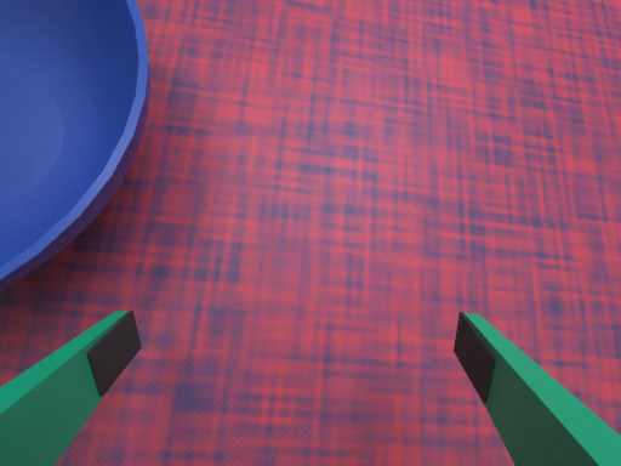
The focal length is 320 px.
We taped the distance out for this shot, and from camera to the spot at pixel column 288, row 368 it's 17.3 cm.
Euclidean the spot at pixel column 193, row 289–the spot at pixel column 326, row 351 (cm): 8.2
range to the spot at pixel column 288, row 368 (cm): 17.3
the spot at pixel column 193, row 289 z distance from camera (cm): 17.7
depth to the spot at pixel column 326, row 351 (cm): 17.8
